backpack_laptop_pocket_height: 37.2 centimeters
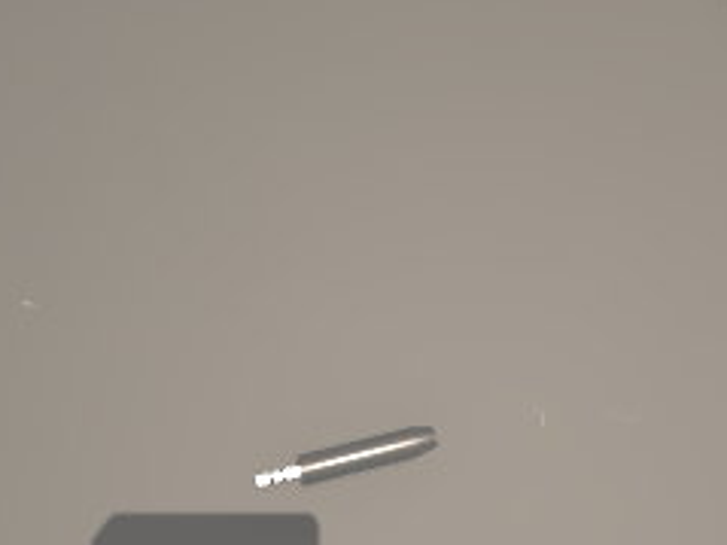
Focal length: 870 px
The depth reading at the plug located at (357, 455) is 25.1 centimeters.
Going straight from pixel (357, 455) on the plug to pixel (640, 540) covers 8.9 centimeters.
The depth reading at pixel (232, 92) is 29.6 centimeters.
